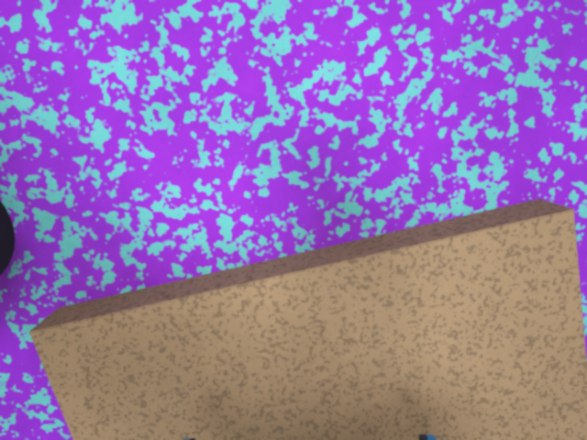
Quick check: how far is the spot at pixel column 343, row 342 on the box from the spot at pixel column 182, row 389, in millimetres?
80 mm
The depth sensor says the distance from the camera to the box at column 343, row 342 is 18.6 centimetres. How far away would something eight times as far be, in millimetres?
1488 mm
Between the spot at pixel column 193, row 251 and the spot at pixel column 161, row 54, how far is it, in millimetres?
88 mm
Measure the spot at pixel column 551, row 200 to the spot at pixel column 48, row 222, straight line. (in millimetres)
233 mm
